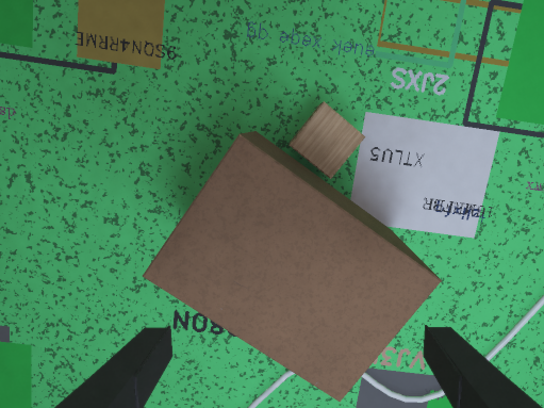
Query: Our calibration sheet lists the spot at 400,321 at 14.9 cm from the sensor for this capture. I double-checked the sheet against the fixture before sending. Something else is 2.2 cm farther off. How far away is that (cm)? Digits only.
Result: 17.1
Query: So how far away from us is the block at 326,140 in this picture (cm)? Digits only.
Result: 18.9
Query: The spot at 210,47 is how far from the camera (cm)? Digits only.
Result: 20.7
